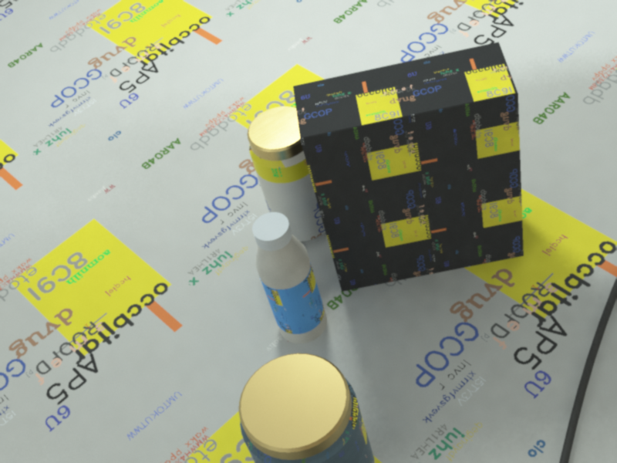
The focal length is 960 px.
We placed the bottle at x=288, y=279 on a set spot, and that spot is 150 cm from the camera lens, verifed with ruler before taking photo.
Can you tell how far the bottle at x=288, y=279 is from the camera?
150 cm
